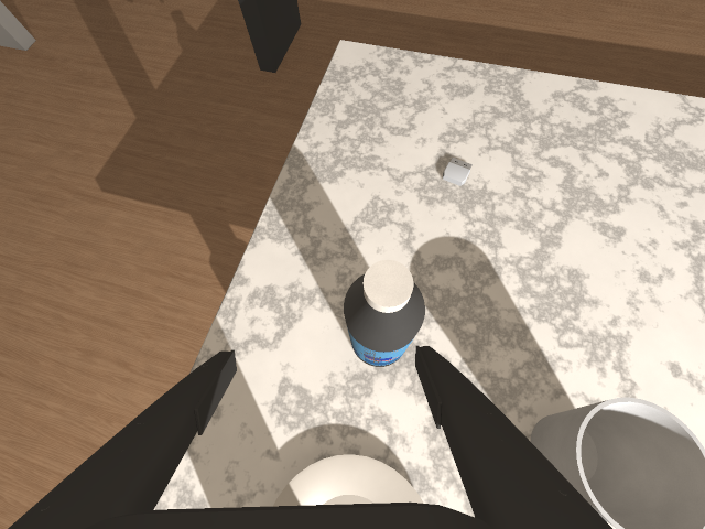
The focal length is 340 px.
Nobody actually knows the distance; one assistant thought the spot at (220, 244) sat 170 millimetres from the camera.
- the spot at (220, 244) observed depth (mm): 1226
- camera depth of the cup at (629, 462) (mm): 283
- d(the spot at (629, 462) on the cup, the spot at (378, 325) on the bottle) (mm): 252
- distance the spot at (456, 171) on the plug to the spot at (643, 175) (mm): 237
